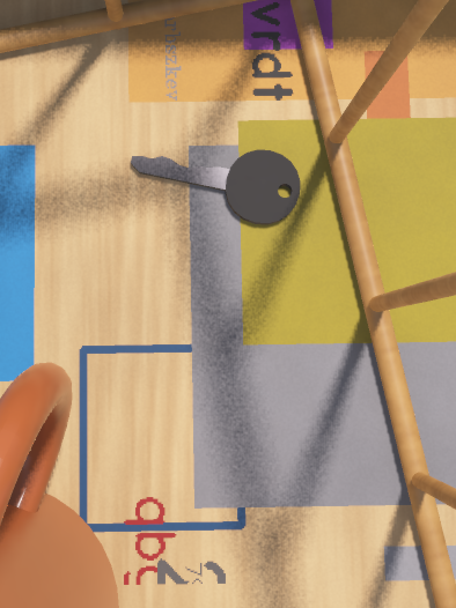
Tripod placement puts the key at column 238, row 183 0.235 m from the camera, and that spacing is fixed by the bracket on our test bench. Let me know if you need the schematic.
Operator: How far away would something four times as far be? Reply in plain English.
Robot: It works out to 0.94 m.
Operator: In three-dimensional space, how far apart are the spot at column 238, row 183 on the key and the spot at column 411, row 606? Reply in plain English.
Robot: I get 0.105 m.
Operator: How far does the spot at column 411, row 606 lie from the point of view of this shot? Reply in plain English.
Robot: The depth is 0.235 m.
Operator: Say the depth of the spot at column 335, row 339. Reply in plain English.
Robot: The depth is 0.237 m.
